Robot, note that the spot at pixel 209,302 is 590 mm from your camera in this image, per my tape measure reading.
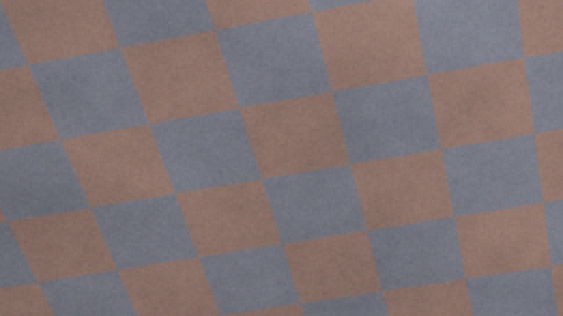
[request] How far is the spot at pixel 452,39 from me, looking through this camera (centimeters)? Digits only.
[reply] 49
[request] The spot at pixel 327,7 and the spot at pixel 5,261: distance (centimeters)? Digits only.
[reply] 21.1
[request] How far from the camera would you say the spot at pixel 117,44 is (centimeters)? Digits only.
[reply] 49.5
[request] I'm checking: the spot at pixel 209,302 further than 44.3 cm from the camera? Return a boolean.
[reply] true
